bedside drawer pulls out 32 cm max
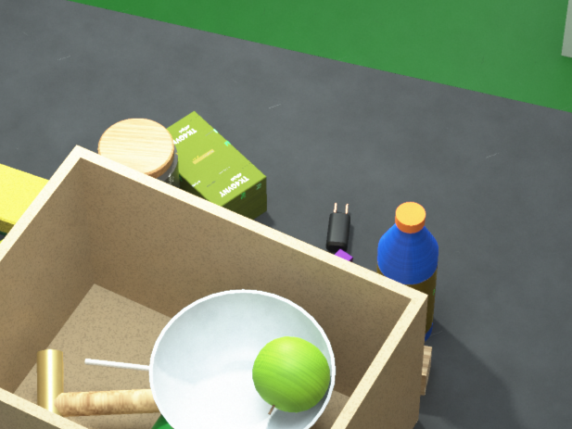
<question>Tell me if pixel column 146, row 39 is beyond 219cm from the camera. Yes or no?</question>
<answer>yes</answer>
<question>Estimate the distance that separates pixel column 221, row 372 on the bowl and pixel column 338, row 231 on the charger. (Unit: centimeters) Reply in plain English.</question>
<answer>I get 32cm.</answer>
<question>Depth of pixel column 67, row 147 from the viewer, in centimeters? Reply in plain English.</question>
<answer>The camera is 272cm from pixel column 67, row 147.</answer>
